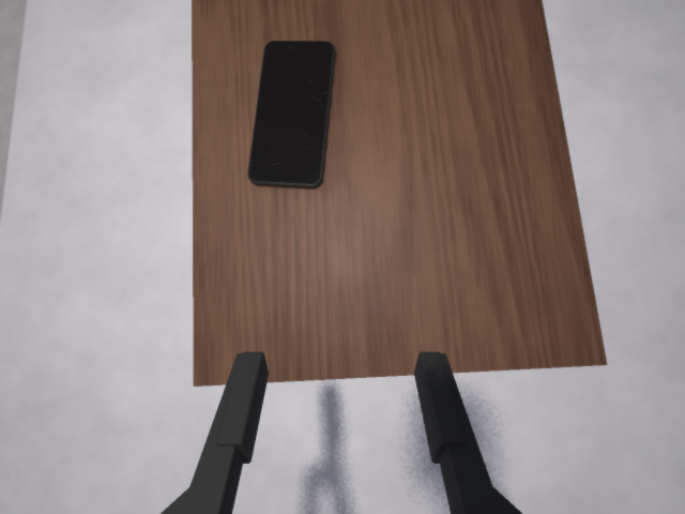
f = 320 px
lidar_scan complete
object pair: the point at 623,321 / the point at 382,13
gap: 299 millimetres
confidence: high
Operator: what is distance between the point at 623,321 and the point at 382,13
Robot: 299 millimetres.
